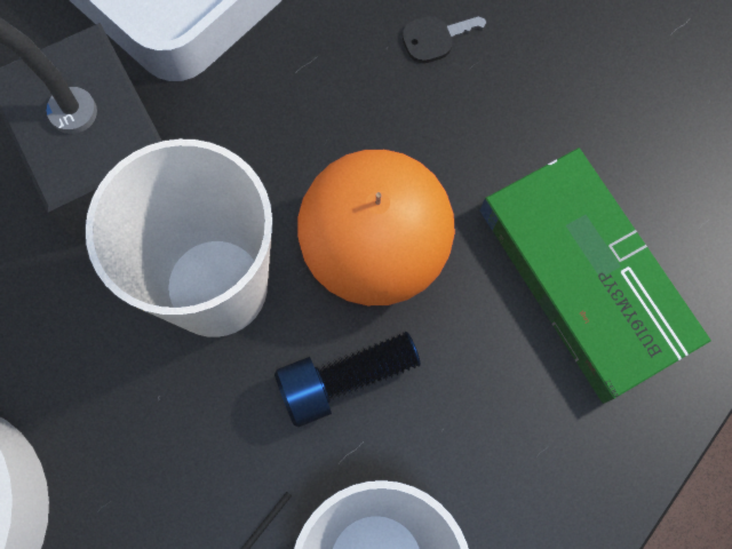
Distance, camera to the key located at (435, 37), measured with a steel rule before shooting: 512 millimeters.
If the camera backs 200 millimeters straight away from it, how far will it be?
712 millimeters
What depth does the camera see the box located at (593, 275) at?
454 millimeters
